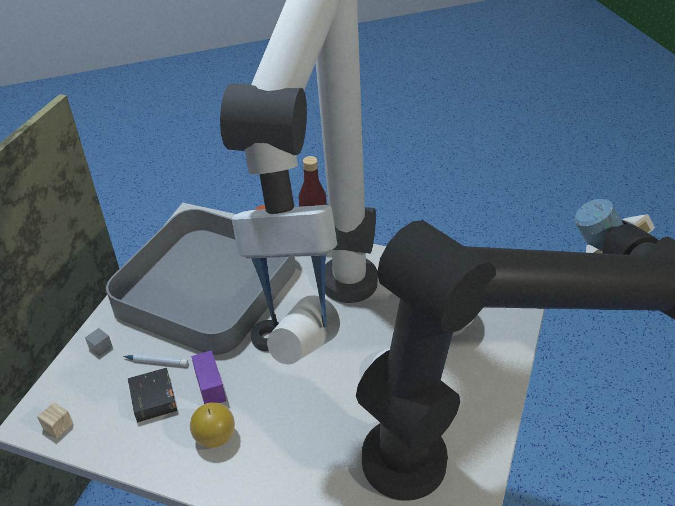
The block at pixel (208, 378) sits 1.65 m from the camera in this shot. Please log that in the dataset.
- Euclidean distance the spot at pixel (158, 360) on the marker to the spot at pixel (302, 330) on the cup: 0.6 m
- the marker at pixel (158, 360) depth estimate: 1.75 m
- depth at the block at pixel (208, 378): 1.65 m
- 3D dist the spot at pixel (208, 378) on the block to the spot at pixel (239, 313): 0.26 m
